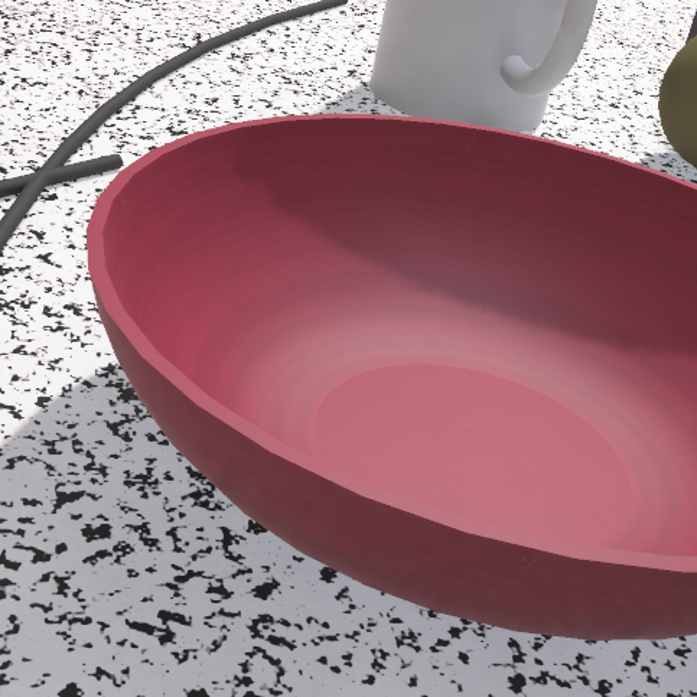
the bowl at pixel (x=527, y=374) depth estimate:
28 centimetres.
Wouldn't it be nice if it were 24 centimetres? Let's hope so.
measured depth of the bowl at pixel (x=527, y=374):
28 centimetres.
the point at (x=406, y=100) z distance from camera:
44 centimetres.
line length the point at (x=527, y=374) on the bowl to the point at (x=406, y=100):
19 centimetres.
